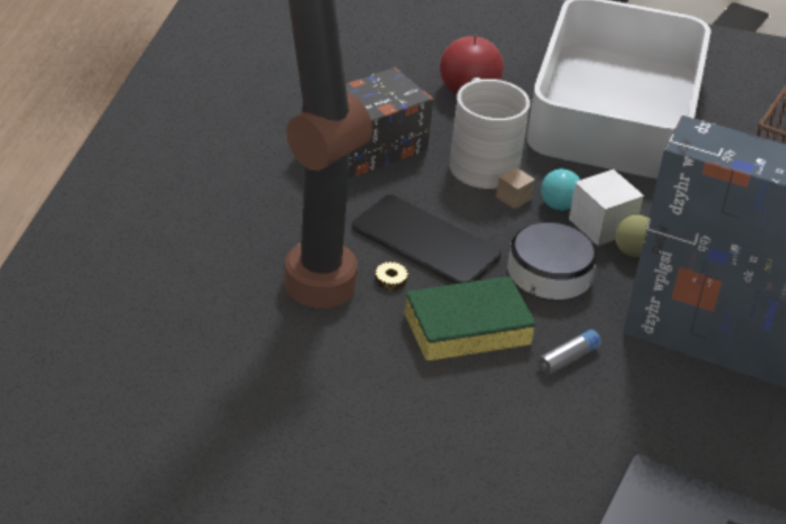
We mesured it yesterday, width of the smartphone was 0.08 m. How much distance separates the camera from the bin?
1.82 m
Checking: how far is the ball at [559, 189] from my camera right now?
1.59 m
